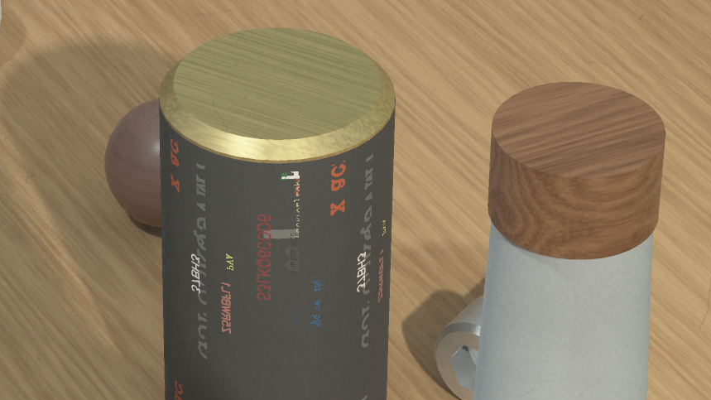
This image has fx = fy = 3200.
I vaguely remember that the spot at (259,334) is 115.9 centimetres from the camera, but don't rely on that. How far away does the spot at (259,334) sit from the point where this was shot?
90.1 centimetres
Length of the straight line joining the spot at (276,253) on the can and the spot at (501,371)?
32.1 centimetres
